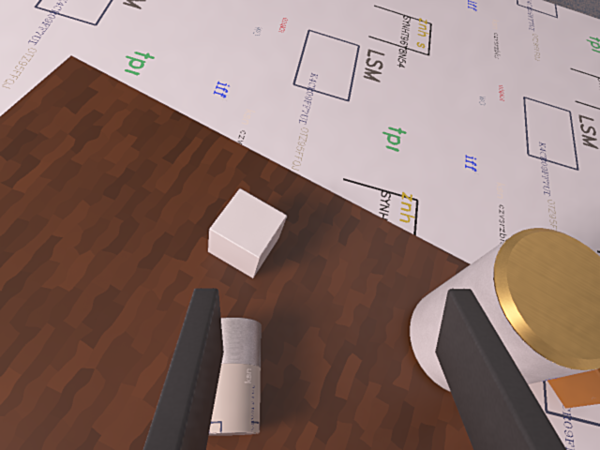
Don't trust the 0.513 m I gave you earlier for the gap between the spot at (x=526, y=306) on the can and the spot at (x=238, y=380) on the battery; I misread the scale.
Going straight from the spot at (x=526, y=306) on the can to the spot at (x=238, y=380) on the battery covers 0.152 m.
